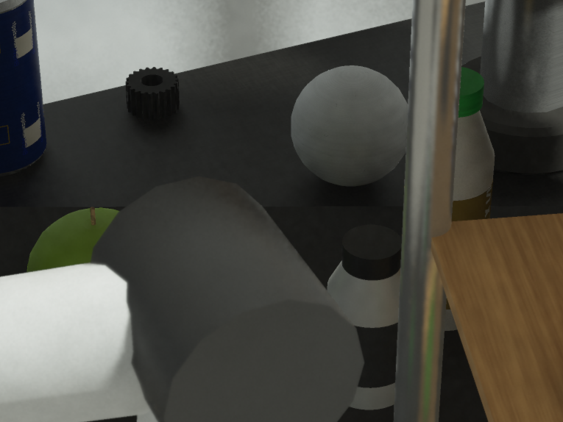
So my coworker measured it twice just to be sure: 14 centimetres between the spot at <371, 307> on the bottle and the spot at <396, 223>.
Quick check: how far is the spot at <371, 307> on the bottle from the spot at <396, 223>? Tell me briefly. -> Straight line: 14 centimetres.
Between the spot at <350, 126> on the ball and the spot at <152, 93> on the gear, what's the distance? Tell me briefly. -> 13 centimetres
